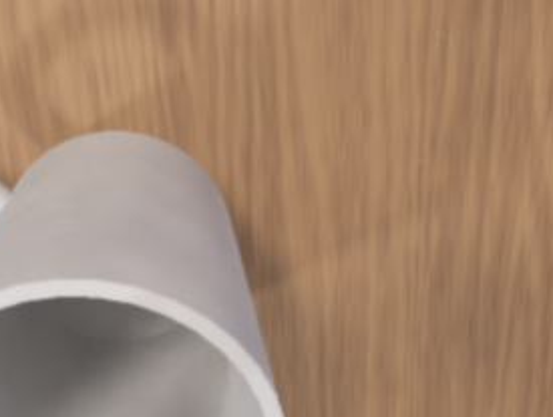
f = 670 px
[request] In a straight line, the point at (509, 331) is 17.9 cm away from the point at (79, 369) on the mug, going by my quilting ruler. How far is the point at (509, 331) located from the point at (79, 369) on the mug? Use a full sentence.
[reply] The Euclidean distance from the point at (79, 369) on the mug to the point at (509, 331) measures 17.9 cm.
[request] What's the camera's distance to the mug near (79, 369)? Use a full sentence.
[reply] The range from the camera to the mug near (79, 369) is 24.5 cm.
